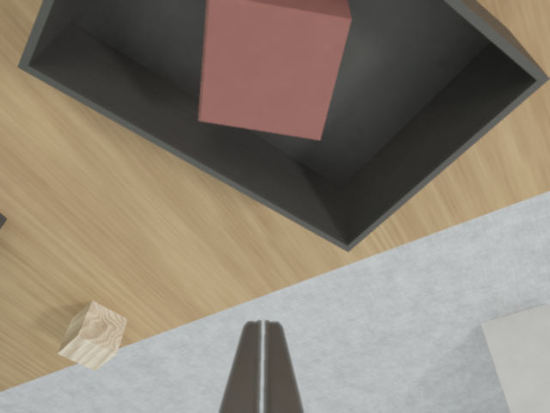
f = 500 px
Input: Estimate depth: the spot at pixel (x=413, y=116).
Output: 25.2 cm
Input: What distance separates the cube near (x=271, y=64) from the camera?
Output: 18.4 cm
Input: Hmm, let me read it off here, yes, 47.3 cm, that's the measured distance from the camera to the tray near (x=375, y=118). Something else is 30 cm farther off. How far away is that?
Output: 77.3 cm
